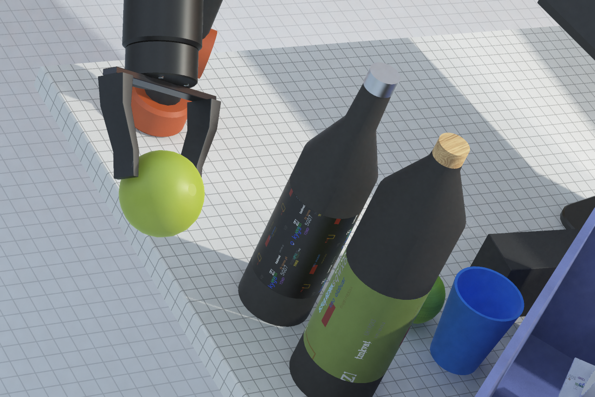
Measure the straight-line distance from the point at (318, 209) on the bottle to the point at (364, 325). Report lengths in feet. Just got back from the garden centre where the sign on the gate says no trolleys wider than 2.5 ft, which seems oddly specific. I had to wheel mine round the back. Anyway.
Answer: 0.4 ft
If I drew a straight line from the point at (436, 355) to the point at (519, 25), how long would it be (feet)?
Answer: 5.8 ft
